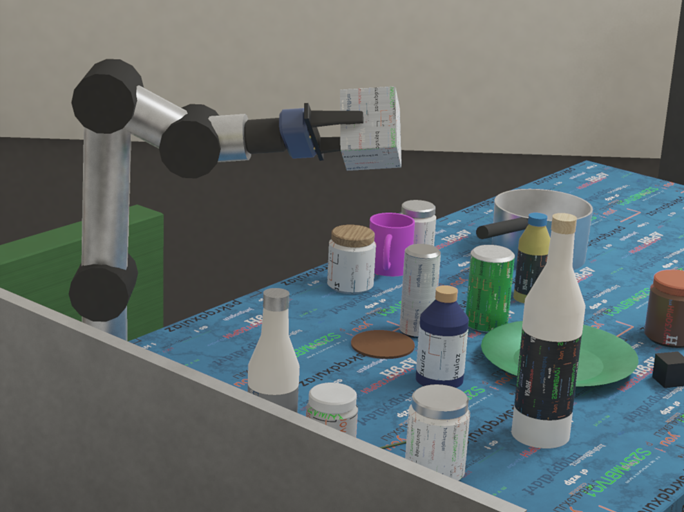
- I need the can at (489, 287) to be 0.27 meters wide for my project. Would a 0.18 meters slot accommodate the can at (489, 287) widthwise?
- yep
